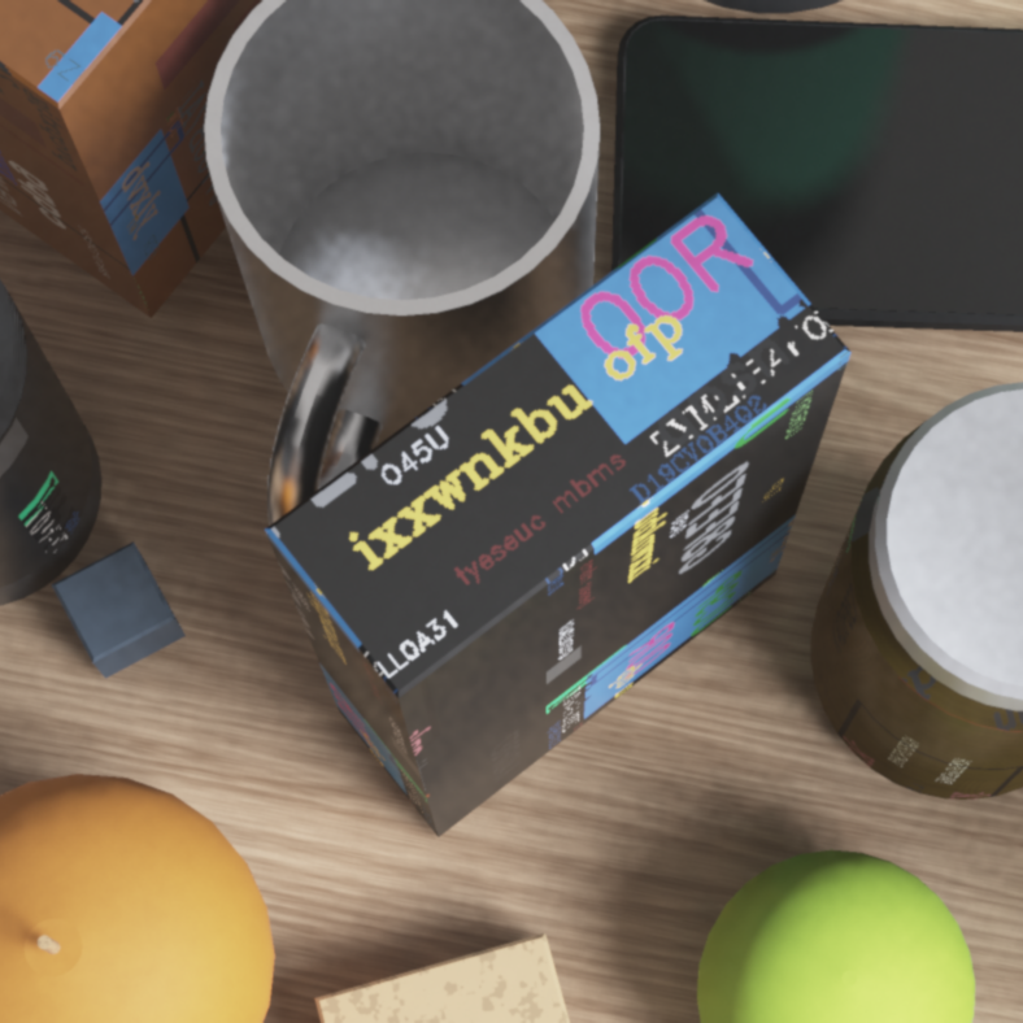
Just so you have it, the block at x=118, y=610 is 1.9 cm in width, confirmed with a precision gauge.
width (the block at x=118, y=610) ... 1.9 cm
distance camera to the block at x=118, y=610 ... 59.9 cm
